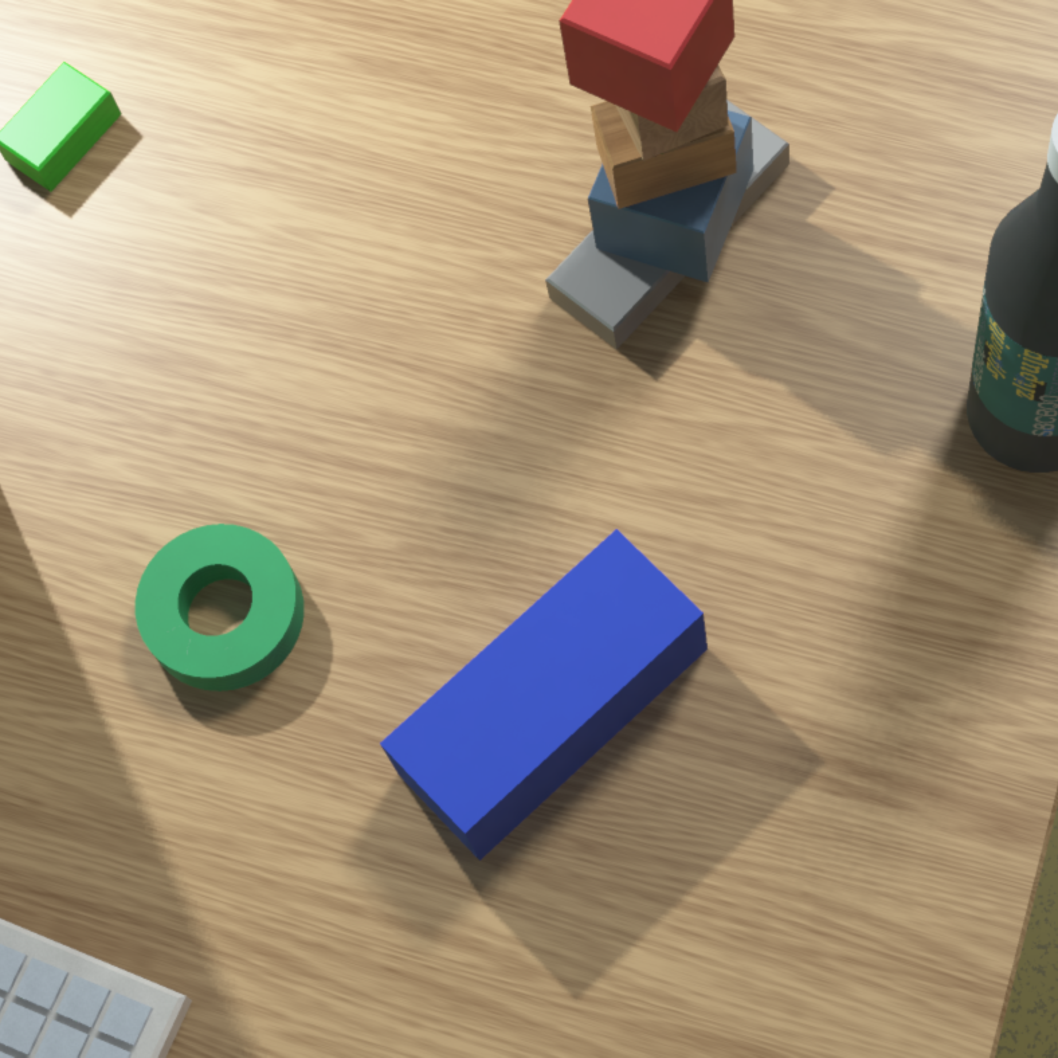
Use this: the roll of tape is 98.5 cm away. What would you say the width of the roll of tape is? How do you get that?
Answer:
Distance from the camera: about 98.5 cm (given)
Edges: (152, 652), (287, 562)
Size in the image = sqrt((287 - 152)^2 + (652 - 562)^2) = 162 px
Focal length: about 2420 px
Actual size = distance from the camera * size in the image / focal length = 98.5 * 162 / 2420 = 6.6 cm
